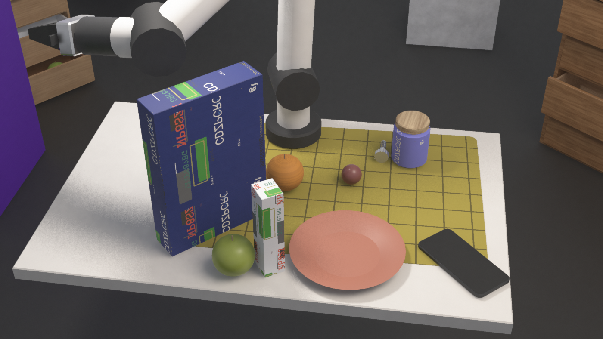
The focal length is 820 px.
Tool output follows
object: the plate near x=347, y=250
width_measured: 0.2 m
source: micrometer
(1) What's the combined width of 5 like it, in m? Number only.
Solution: 1
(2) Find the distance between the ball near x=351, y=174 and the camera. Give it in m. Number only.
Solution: 1.55
